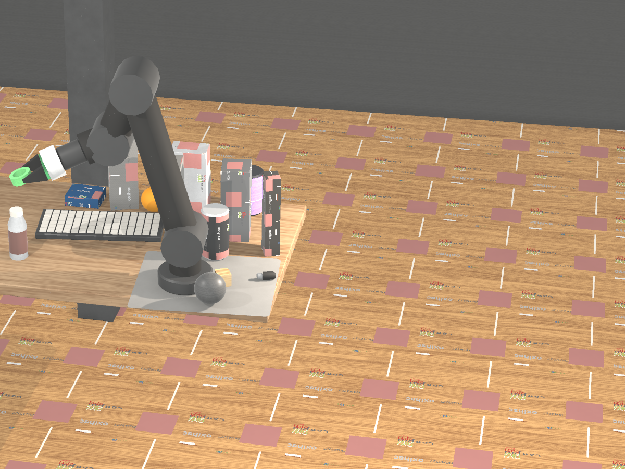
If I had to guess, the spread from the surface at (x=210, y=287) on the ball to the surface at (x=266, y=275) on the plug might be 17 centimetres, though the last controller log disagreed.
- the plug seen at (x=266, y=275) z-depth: 393 centimetres
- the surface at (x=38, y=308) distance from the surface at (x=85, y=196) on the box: 132 centimetres
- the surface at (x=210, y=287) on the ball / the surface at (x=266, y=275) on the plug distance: 19 centimetres
